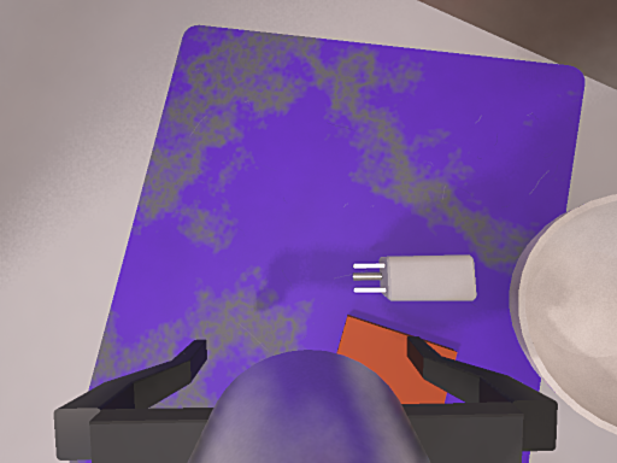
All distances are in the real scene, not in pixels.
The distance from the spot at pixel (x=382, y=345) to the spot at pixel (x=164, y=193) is 17.2 centimeters.
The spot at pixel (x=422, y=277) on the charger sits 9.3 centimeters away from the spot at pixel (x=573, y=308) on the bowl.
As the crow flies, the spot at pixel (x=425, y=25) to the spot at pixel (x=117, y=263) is 26.3 centimeters.
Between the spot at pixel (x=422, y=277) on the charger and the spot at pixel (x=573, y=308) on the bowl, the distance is 9.3 centimeters.
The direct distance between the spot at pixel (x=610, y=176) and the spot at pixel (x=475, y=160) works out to 7.4 centimeters.
